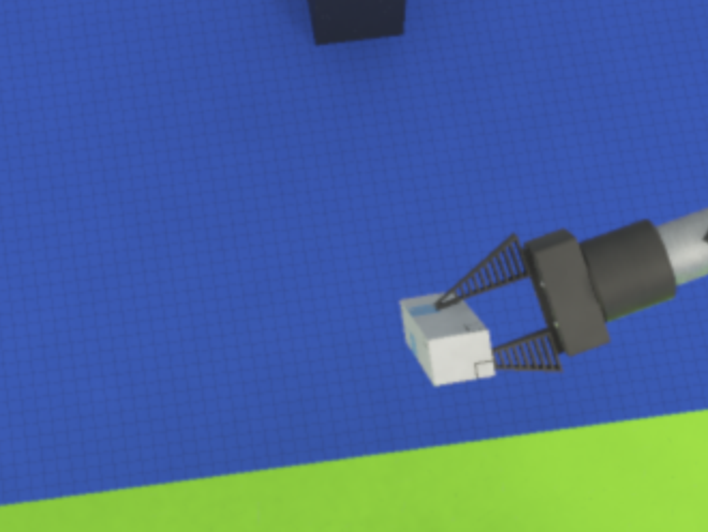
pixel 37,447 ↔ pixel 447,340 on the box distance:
1.2 metres
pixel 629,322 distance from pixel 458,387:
0.2 metres
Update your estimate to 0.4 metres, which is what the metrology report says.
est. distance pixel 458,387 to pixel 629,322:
0.4 metres
